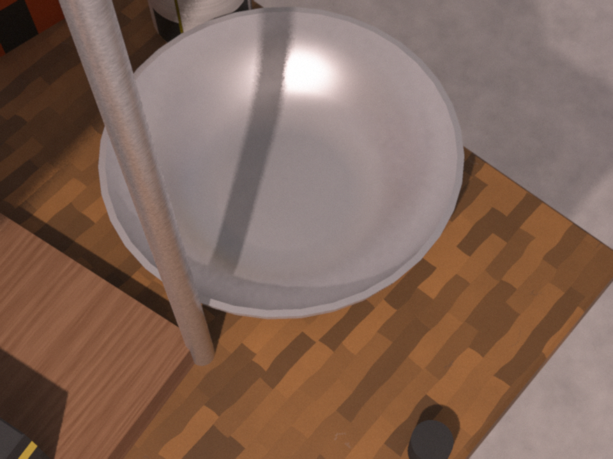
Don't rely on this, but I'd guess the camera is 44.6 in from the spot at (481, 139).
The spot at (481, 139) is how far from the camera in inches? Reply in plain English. The distance between the lens and the spot at (481, 139) is 55.8 in.
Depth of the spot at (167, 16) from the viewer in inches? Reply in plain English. The camera is separated from the spot at (167, 16) by 18.4 in.
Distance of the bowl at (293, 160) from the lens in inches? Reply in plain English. Measured from the camera, the bowl at (293, 160) is 17.9 in away.
